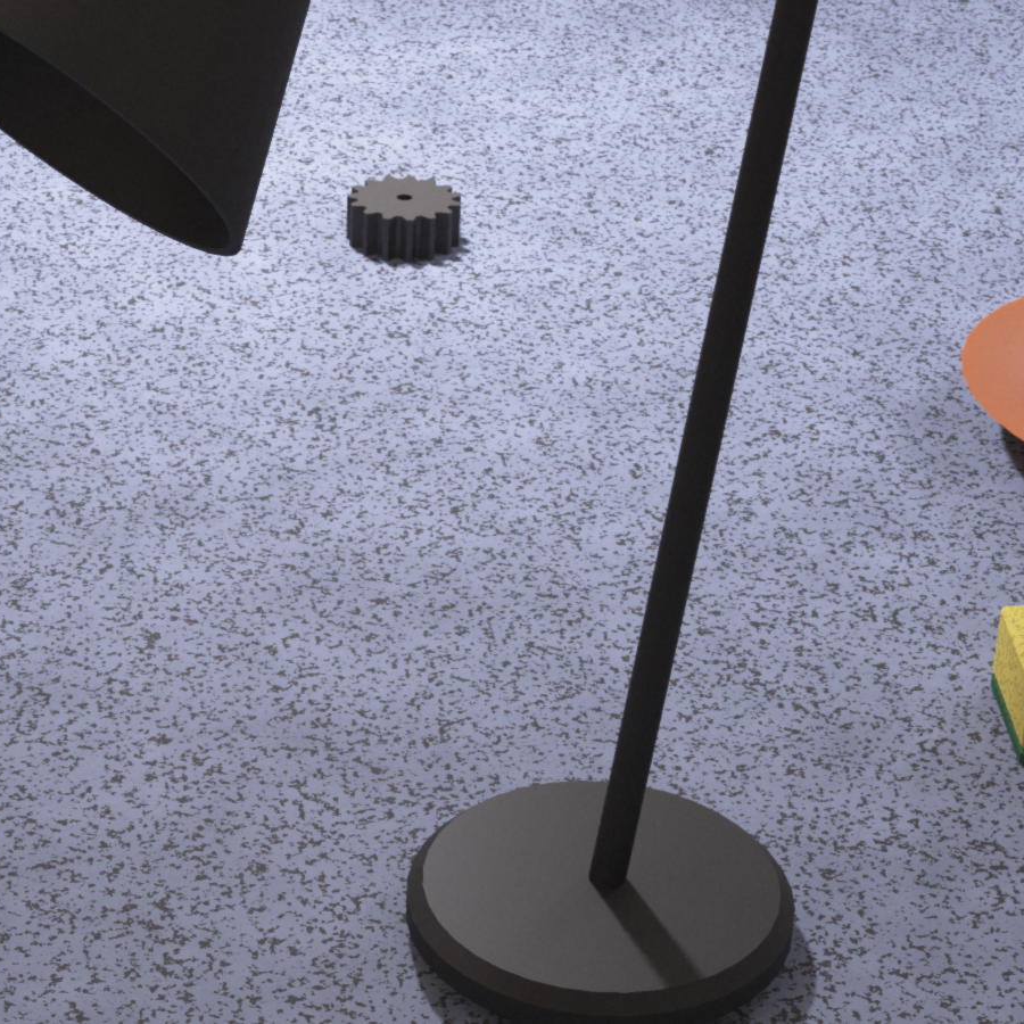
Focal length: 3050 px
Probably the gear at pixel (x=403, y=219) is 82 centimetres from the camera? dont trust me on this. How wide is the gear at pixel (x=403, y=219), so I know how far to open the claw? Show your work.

Depth ~ 143.2 cm
Edges: (347, 219), (460, 219)
Apparent span = 460 - 347 = 113 px
Actual span = depth * apparent span / focal length = 143.2 * 113 / 3050 = 5.3 cm
